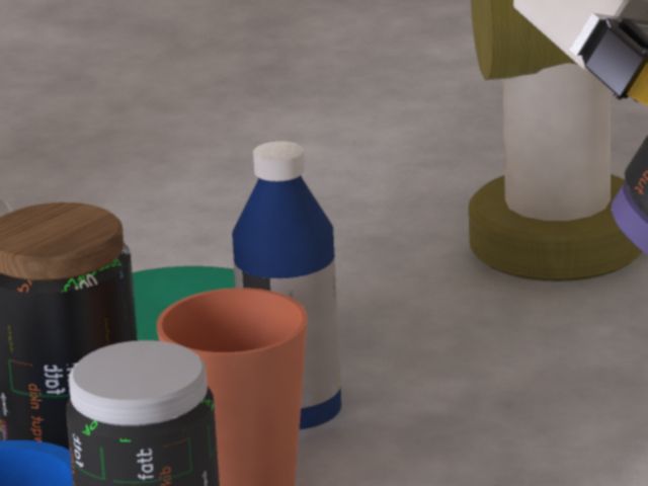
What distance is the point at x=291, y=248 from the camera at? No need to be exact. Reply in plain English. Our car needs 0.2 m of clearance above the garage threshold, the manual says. The point at x=291, y=248 sits 1.6 m from the camera.
